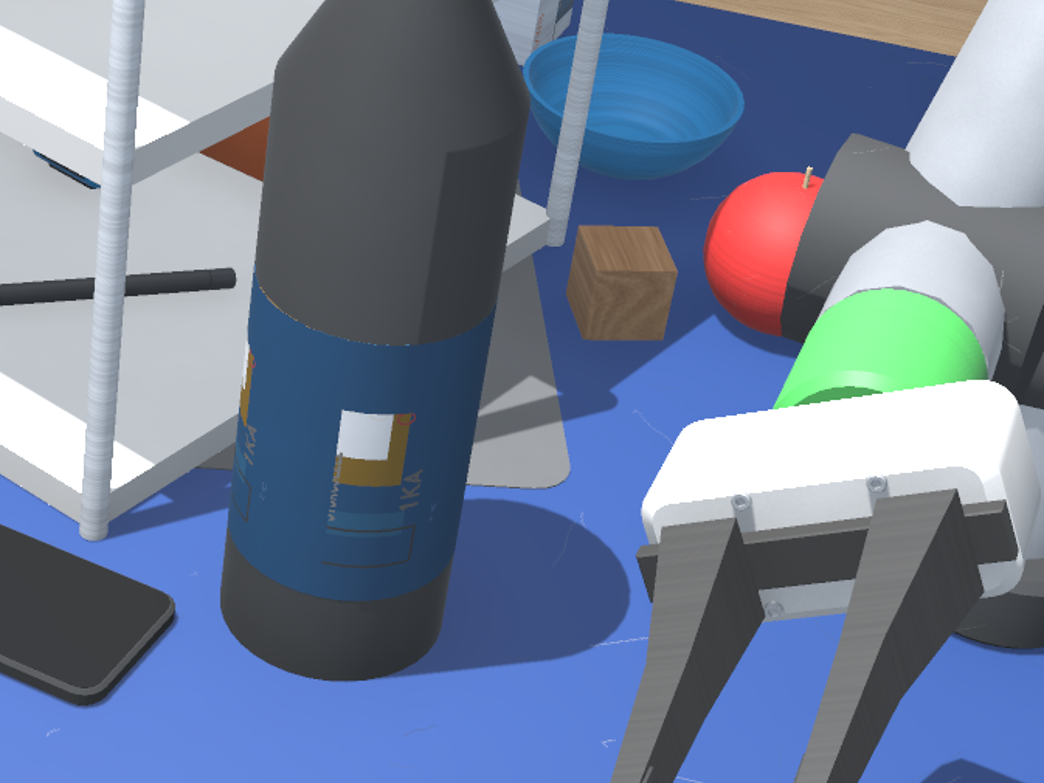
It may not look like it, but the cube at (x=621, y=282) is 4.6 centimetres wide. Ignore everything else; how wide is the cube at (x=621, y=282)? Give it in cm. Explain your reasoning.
True size = 4.6 cm, as given
Answer: 4.6 cm
